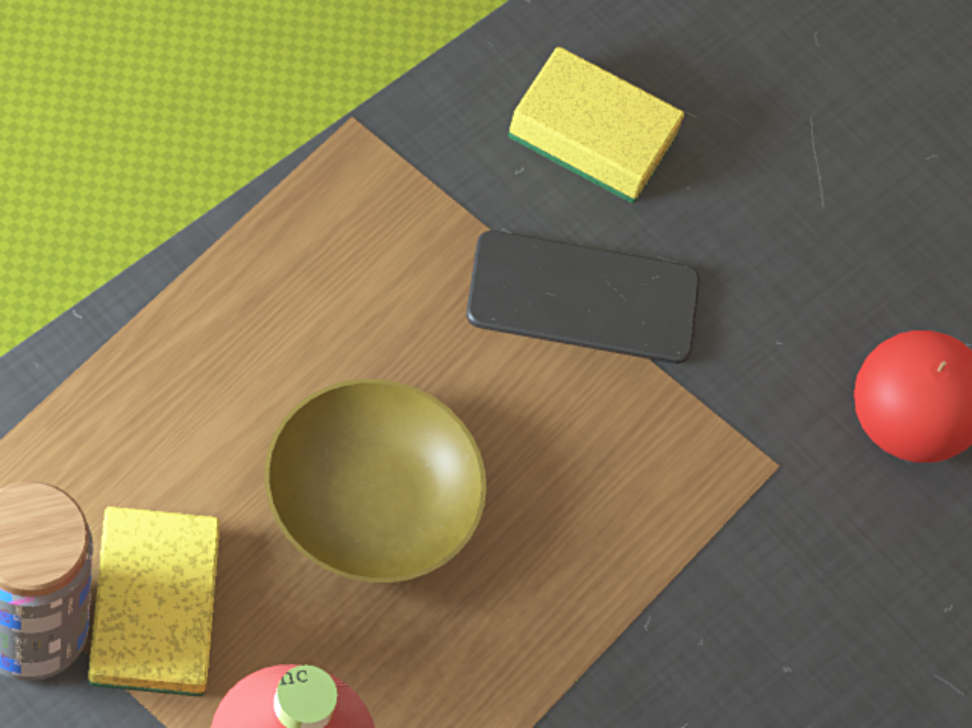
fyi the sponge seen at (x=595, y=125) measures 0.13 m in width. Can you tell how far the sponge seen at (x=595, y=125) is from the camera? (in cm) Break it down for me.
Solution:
Physical span = 13.0 cm (as stated)
Edge pixels: (529, 88), (661, 159)
Apparent span = sqrt((661 - 529)**2 + (159 - 88)**2) = 150 px
Focal length ~ 3010 px
Depth = focal length * physical span / apparent span = 3010 * 13.0 / 150 = 260.9 cm
